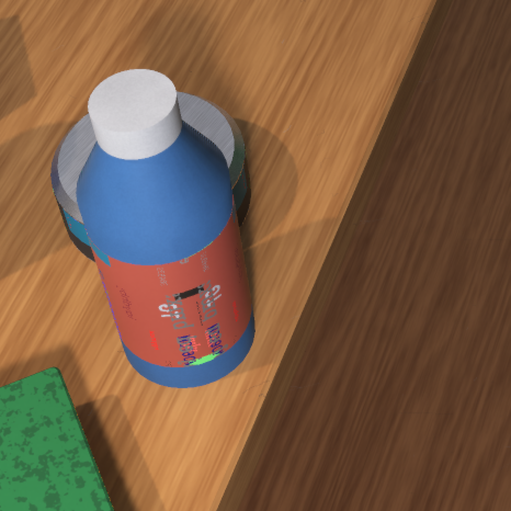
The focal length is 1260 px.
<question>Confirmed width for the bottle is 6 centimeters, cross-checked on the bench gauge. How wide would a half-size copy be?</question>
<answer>3 centimeters</answer>
